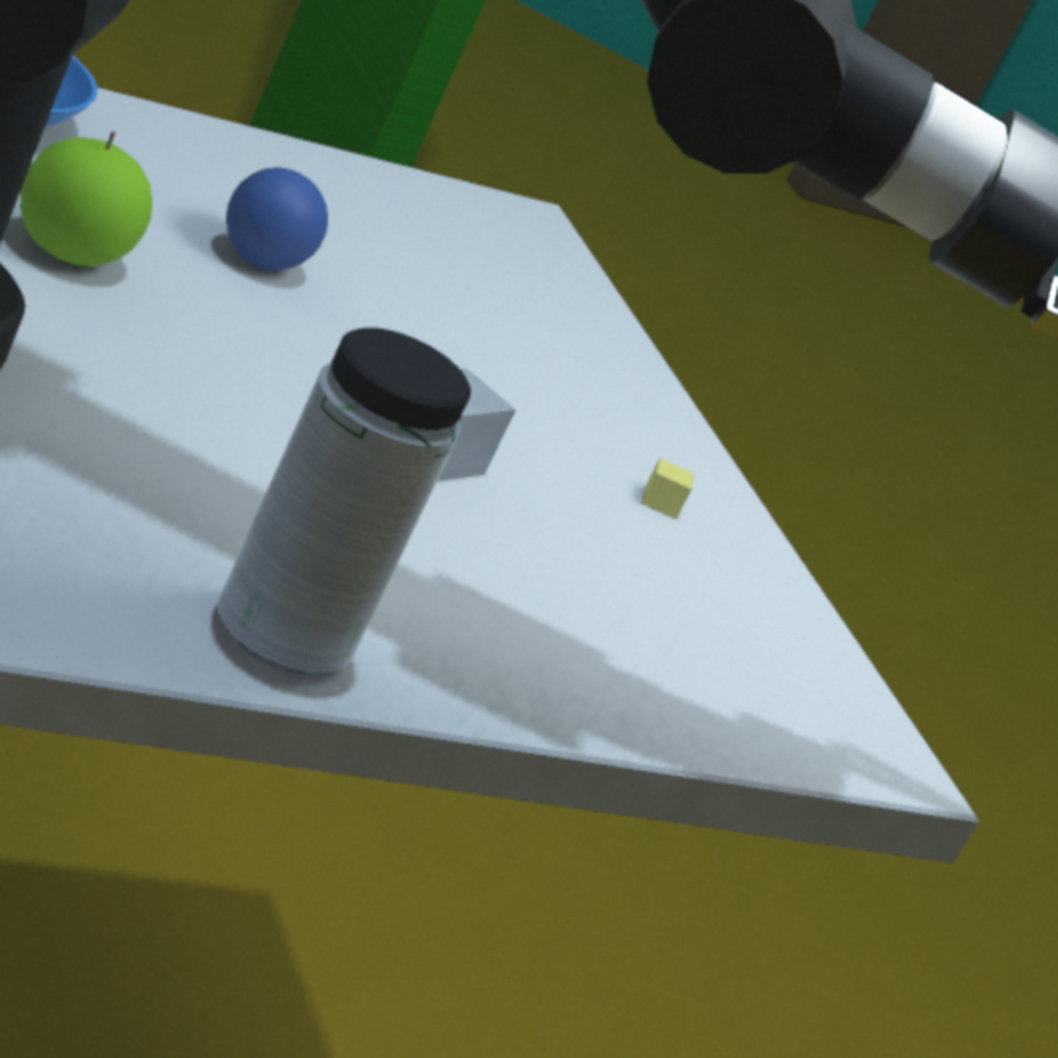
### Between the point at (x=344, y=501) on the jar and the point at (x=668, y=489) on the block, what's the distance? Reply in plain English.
About 0.37 m.

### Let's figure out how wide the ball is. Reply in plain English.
I'd say 0.05 m.

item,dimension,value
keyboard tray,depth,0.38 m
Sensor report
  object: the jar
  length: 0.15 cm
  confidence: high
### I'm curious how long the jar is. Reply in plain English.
It looks closer to 0.15 m, so I'd double-check that 0.15 cm.

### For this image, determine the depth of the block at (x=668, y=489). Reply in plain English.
Approximately 1.56 m.

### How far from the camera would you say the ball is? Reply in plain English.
Somewhere near 1.59 m.

